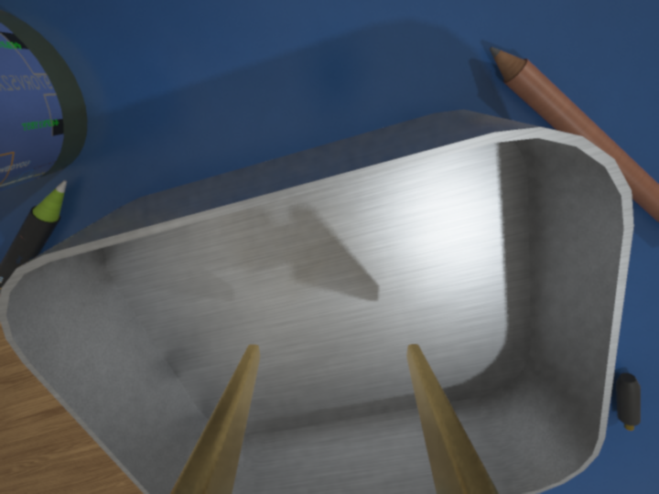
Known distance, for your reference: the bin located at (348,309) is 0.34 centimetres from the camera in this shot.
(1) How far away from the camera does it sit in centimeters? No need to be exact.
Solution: Roughly 19 centimetres. The 0.34 centimetres figure must have the wrong number or unit.
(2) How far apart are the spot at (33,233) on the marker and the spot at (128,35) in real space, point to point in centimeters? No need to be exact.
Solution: Straight line: 10 centimetres.
